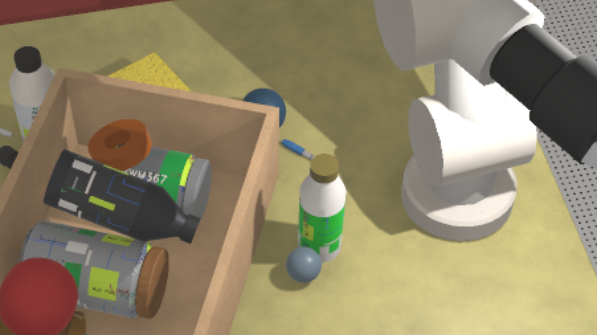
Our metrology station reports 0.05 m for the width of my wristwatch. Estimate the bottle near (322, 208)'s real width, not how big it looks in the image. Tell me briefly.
Approximately 0.05 m.

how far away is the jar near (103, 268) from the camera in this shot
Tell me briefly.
Around 1.27 m.

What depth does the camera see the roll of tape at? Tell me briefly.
About 1.36 m from the camera.

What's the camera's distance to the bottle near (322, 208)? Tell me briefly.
1.28 m.

